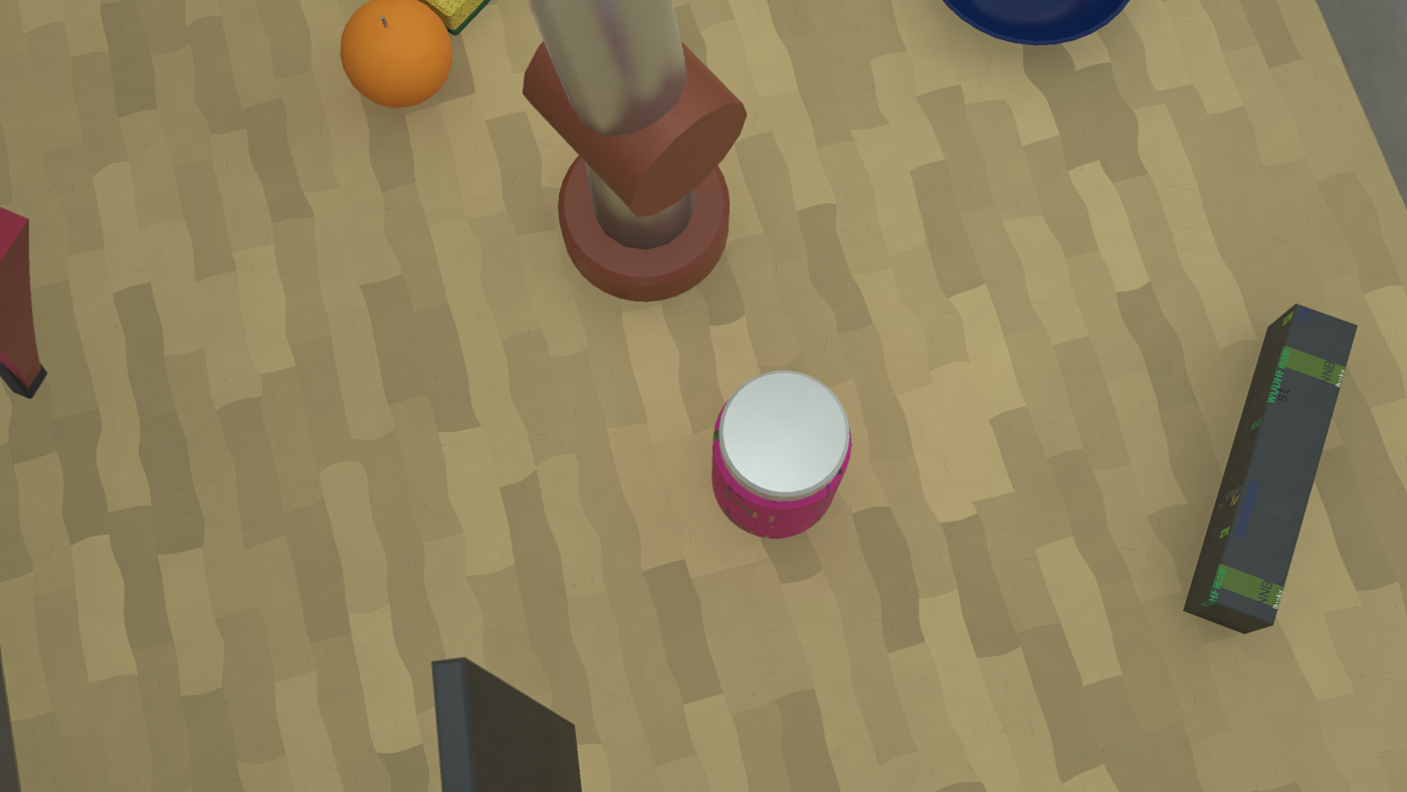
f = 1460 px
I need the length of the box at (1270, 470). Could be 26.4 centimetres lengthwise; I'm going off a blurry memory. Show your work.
Depth ≈ 80.2 cm
Endpoints: (1225, 626), (1319, 312)
Size in the image = √((1319 - 1225)² + (626 - 312)²) = 328 px
Actual size = depth × size in the image / focal length = 80.2 × 328 / 1460 = 18.0 cm
